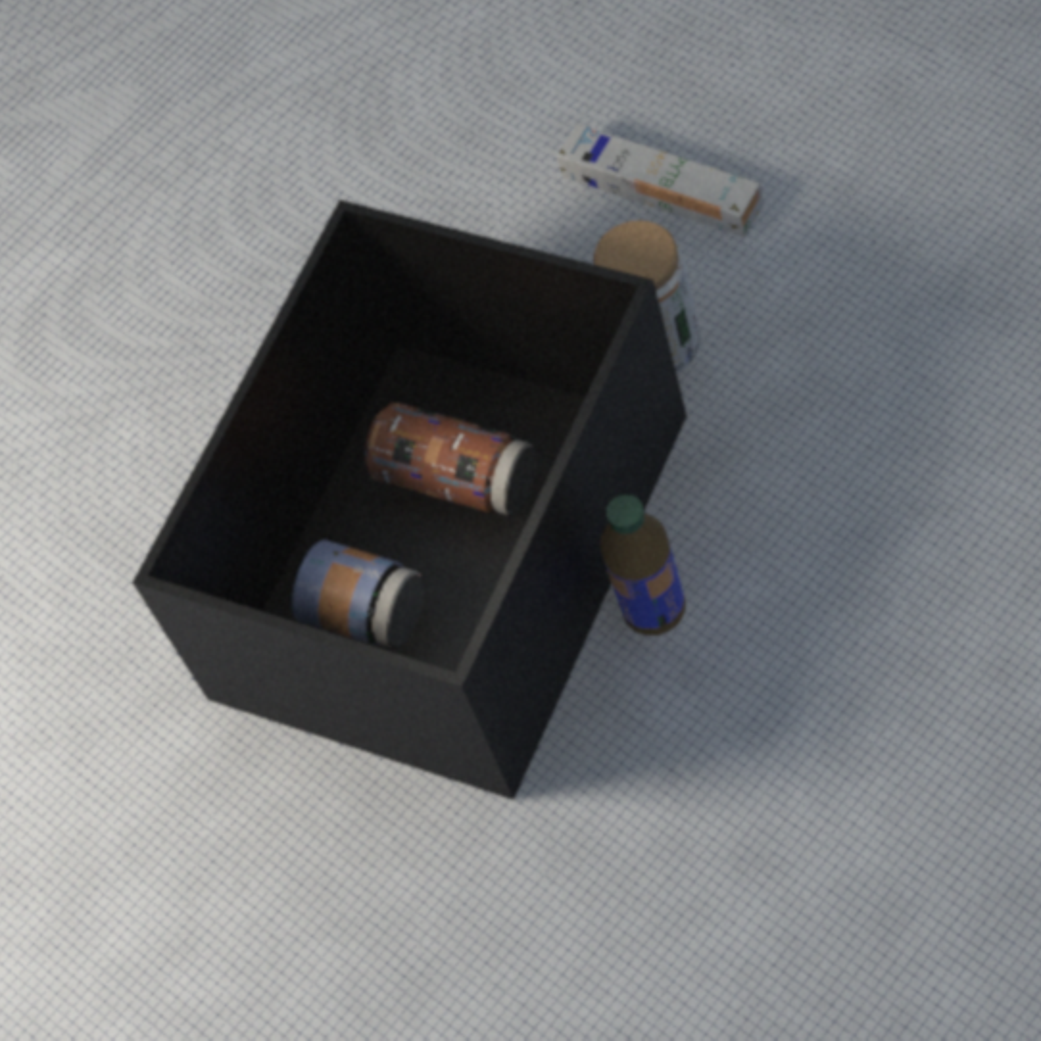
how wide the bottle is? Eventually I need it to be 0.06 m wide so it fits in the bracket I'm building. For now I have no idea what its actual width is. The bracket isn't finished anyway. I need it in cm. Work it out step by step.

Distance ≈ 226.1 cm
Endpoints: (609, 575), (673, 555)
Span in the image = √((673 - 609)² + (575 - 555)²) = 67 px
Focal length ≈ 2700 px
Actual span = distance · span in the image / focal length = 226.1 · 67 / 2700 = 5.6 cm
